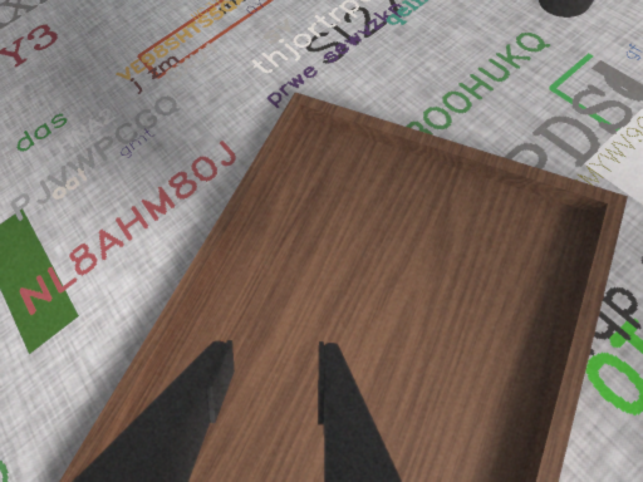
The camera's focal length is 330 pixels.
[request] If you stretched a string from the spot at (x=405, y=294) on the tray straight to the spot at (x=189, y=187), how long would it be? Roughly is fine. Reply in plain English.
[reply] Close to 14 centimetres.
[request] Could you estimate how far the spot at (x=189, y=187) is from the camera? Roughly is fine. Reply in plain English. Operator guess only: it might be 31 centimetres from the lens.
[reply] I'd estimate 20 centimetres.
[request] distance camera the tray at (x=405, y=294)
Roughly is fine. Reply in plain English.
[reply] Somewhere near 16 centimetres.
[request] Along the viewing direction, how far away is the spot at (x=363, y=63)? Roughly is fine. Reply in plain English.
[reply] That's 21 centimetres.
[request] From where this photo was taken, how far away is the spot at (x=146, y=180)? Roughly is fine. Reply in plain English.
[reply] Approximately 20 centimetres.
